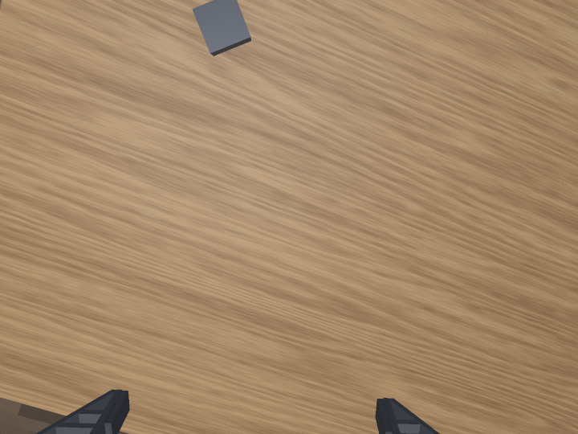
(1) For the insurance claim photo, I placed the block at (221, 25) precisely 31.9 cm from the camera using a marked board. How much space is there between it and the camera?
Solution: The camera is 31.9 cm from the block at (221, 25).
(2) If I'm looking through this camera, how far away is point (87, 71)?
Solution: 34.9 cm from the camera.
